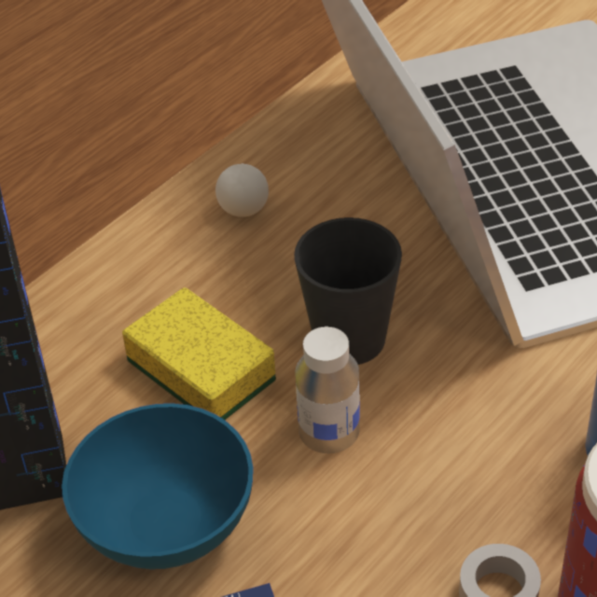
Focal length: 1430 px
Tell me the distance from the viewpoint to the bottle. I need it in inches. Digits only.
37.5
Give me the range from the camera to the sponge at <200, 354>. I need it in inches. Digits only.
40.1
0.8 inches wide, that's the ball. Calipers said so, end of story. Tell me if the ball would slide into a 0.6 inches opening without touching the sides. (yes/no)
No.
